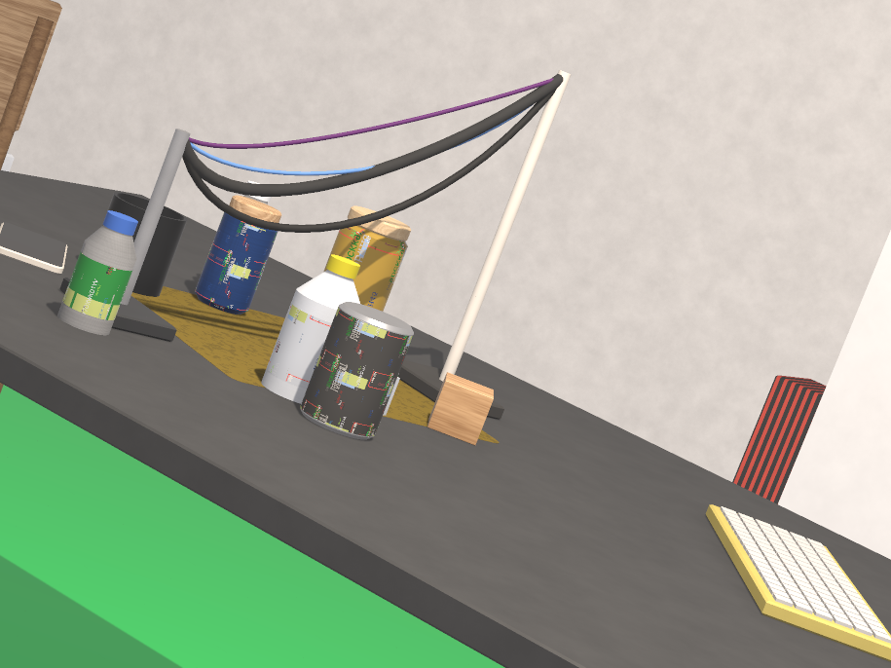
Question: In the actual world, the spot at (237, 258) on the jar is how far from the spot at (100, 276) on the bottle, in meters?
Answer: ~0.37 metres

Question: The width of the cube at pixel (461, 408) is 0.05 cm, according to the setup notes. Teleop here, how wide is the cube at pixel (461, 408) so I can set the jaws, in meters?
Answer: 0.05 cm can't be right. It looks like about 0.05 metres.

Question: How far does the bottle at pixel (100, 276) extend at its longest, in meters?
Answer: ~0.11 metres

